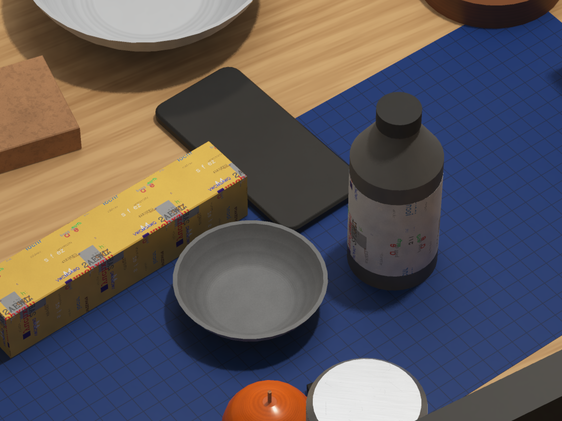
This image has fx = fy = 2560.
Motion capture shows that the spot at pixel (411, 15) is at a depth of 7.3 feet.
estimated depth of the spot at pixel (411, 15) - 7.3 feet
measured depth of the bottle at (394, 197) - 6.4 feet
